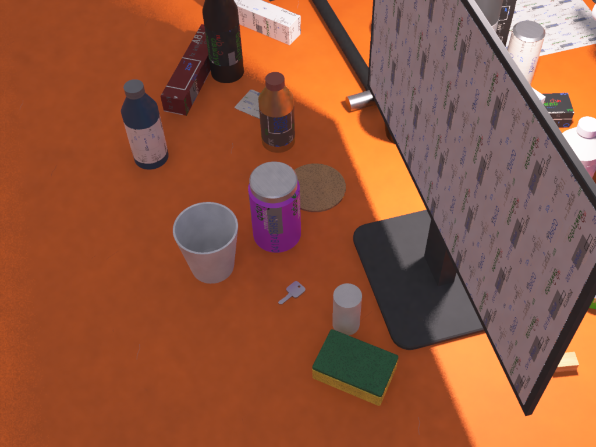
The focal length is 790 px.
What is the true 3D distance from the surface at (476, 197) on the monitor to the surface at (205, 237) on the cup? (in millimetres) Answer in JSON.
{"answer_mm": 447}

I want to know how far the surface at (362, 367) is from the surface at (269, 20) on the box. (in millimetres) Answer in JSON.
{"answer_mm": 716}

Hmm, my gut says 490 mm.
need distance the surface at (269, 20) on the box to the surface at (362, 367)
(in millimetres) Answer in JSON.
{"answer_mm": 716}

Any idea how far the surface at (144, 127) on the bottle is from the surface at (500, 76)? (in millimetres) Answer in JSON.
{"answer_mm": 631}

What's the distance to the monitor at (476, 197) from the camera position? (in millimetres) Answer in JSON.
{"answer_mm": 880}

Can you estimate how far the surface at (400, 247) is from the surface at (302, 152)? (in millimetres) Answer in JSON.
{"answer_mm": 249}

